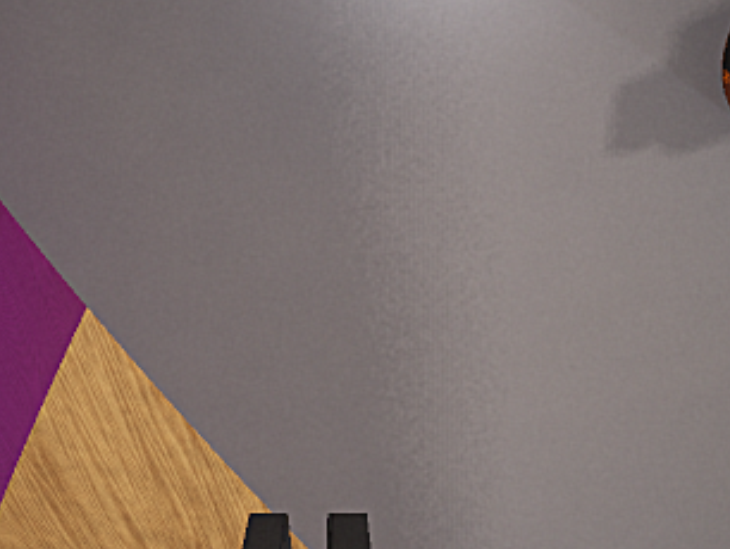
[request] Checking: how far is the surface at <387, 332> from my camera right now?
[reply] 0.256m
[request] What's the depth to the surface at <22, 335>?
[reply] 0.688m
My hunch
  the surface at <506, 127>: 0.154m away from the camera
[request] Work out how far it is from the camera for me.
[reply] 0.218m
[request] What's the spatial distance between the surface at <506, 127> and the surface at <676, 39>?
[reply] 0.06m
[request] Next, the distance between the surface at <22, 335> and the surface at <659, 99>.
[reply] 0.651m
